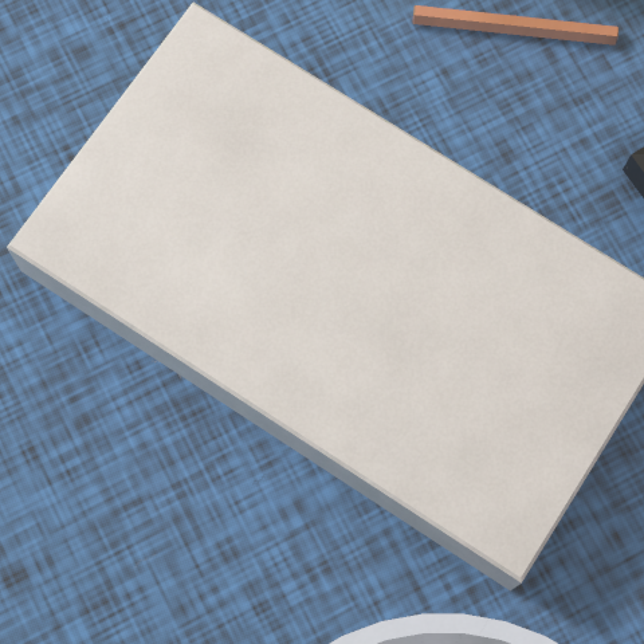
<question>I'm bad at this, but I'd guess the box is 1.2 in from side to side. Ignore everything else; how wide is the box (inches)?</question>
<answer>3.1 in.</answer>
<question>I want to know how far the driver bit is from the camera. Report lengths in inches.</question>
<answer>14.8 in.</answer>
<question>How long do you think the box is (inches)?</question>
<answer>5.5 in.</answer>
